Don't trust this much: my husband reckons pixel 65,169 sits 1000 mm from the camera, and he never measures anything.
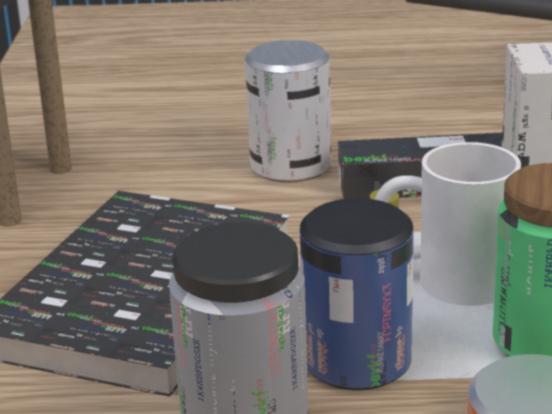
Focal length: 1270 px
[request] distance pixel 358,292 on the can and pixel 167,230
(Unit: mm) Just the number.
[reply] 247
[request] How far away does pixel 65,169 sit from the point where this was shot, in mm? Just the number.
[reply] 1160
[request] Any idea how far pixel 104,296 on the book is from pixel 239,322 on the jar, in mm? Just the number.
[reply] 226
